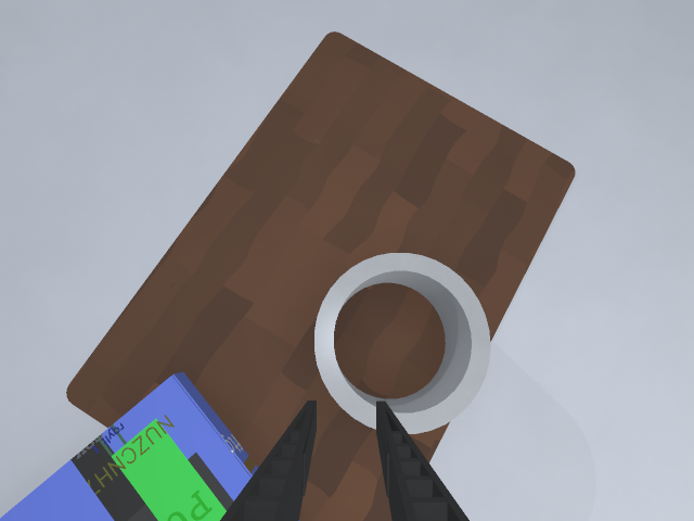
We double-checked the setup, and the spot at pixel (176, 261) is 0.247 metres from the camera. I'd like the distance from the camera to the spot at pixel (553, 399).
0.243 metres.
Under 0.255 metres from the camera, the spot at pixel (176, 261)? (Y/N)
Y.
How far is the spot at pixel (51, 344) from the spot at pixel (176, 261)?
0.088 metres.
